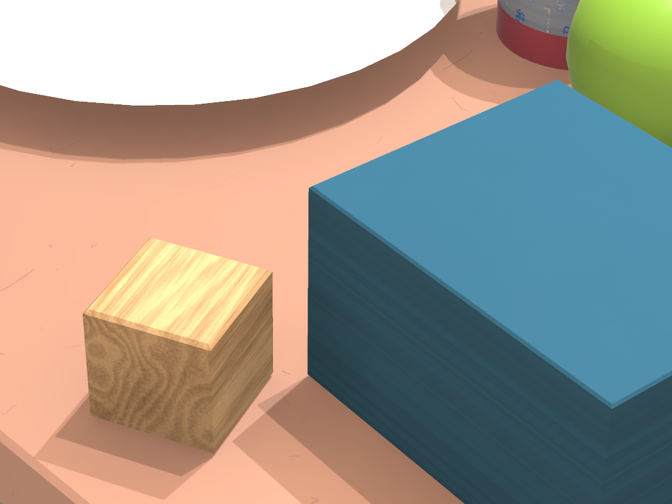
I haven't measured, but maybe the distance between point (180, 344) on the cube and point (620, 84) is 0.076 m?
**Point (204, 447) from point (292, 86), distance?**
0.18 m

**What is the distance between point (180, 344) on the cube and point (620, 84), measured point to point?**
0.205 m

